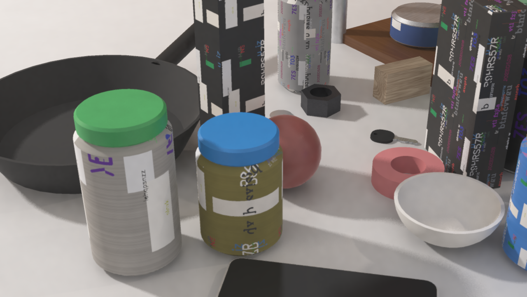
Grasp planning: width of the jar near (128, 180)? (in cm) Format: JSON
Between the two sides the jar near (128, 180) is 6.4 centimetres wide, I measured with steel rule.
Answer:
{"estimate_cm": 6.4}
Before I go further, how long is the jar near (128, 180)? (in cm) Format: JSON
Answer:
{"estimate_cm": 13}
